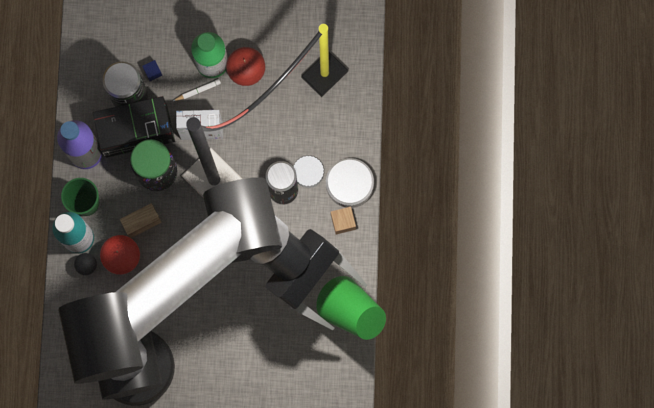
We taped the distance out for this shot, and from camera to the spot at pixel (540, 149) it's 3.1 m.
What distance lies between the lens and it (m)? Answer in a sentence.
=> The camera is 3.1 m from the spot at pixel (540, 149).
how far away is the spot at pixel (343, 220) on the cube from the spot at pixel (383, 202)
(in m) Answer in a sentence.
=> It comes to 0.77 m.
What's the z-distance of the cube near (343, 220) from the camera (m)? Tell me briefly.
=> Depth: 2.32 m.
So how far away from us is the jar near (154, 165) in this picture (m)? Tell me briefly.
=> 2.27 m.
